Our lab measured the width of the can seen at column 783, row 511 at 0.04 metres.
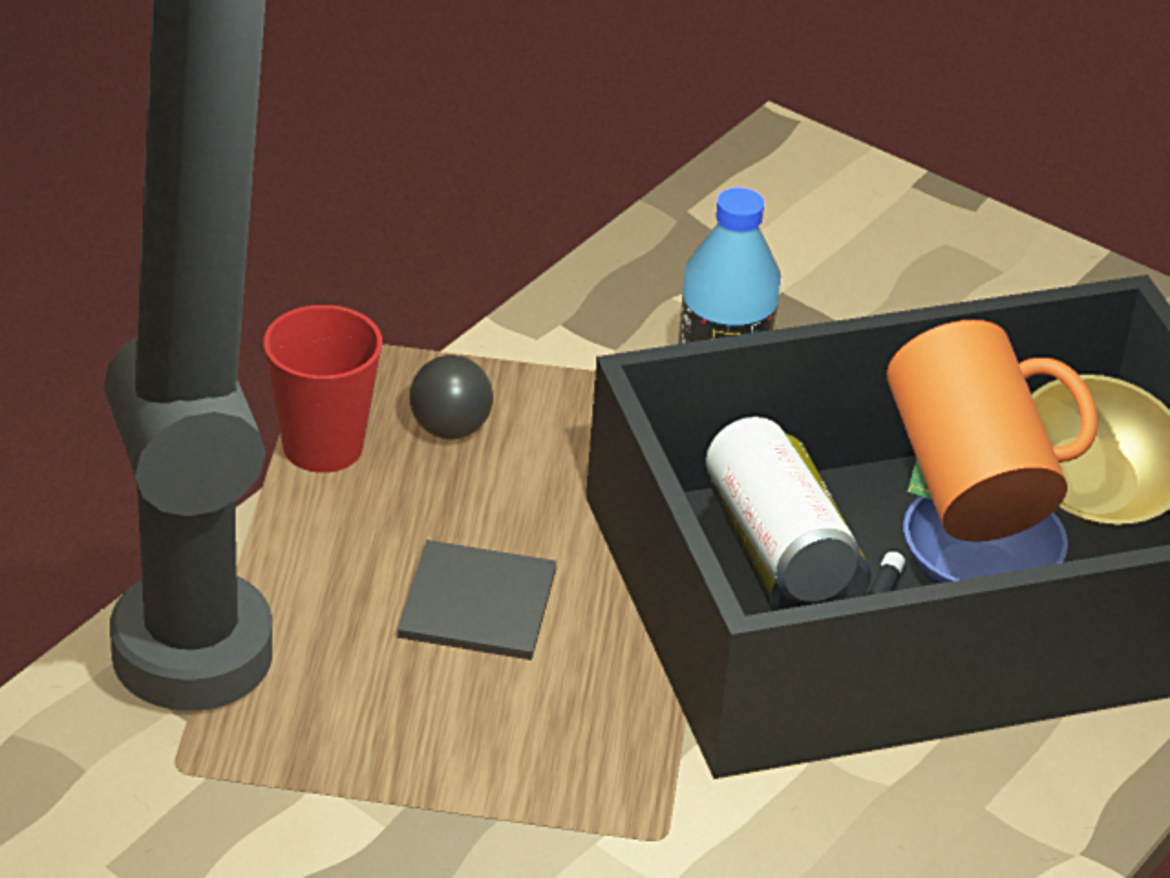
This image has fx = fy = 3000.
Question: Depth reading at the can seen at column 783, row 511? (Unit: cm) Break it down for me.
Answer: True span = 4.0 cm (as stated)
Edges: (746, 534), (817, 486)
Apparent span = √((817 - 746)² + (534 - 486)²) = 86 px
Distance = focal length · true span / apparent span = 3000 · 4.0 / 86 = 139.5 cm
